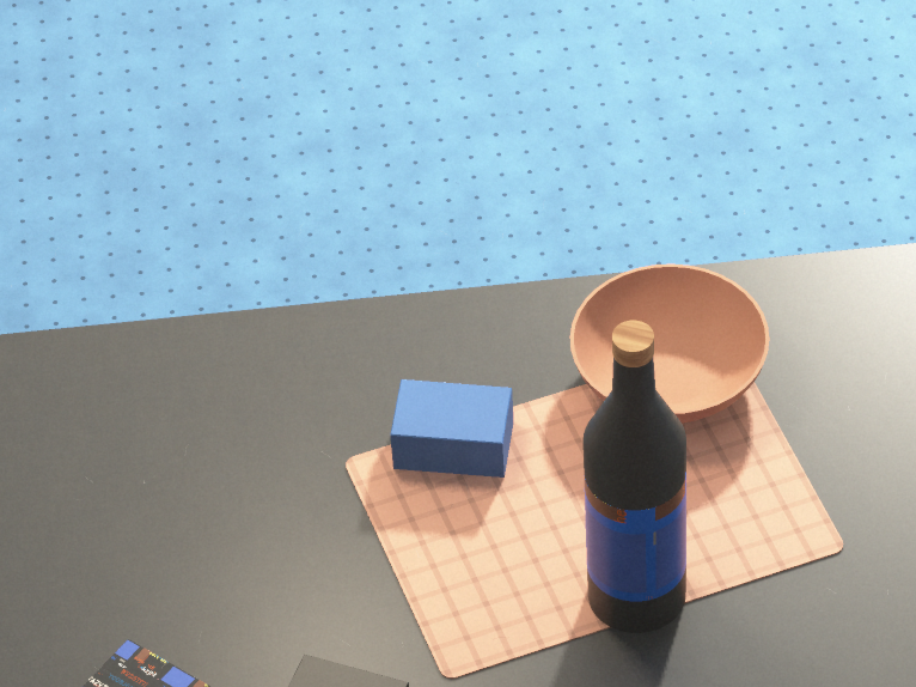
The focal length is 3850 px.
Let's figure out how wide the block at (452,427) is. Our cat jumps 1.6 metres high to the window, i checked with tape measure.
0.09 metres
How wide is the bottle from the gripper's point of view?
0.07 metres
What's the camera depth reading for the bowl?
3.14 metres
